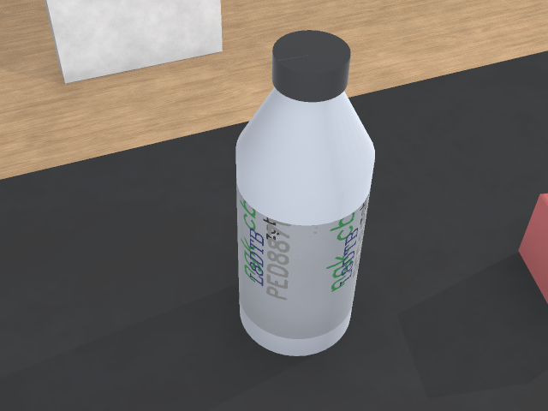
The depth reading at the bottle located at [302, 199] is 0.293 m.
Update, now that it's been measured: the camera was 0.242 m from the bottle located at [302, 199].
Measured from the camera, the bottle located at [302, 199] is 0.242 m away.
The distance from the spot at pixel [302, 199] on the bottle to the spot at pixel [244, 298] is 0.075 m.
